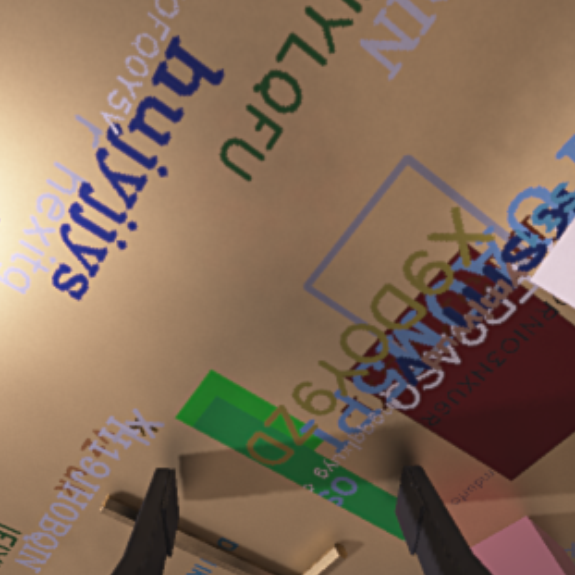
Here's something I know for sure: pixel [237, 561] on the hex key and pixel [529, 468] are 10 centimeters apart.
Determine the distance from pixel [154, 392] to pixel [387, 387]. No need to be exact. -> It comes to 7 centimeters.
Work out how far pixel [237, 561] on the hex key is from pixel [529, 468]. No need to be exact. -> 10 centimeters
